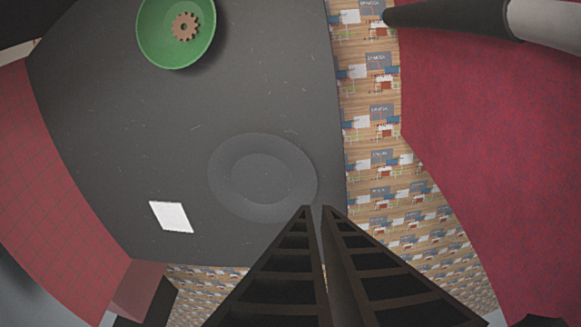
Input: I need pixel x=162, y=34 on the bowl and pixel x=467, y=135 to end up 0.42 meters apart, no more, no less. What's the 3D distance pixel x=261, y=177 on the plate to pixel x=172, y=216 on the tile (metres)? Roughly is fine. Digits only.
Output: 0.26
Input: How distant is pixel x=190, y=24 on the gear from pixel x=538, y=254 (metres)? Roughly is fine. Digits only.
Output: 0.7
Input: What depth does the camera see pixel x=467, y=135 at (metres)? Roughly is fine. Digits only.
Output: 0.49
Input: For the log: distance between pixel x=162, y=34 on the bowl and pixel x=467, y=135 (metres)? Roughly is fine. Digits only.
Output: 0.7
